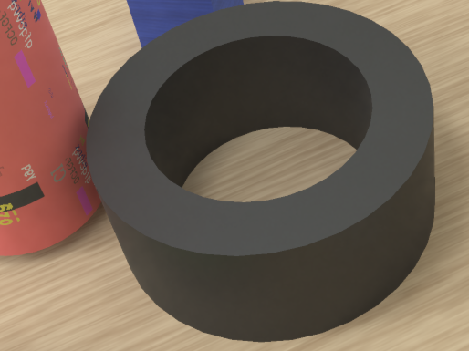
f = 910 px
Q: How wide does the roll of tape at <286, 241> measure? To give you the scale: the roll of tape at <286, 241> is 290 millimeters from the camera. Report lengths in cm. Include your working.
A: Distance = 29.0 cm (as stated)
Endpoints: (117, 236), (431, 101)
Size in the image = sqrt((431 - 117)**2 + (236 - 101)**2) = 342 px
True size = distance * size in the image / focal length = 29.0 * 342 / 910 = 10.9 cm
